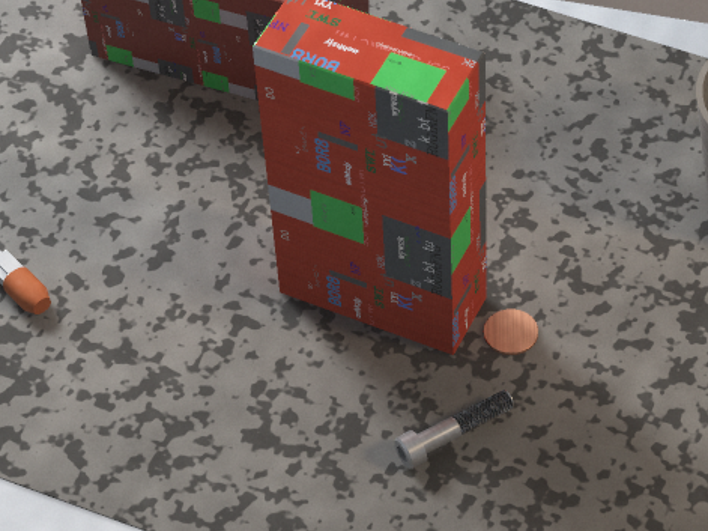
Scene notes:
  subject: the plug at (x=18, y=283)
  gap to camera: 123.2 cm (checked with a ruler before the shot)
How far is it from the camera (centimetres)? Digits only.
123.2
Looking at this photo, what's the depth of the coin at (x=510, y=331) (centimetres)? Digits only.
121.5
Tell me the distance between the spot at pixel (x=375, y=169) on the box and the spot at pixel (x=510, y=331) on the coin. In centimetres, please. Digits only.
13.4
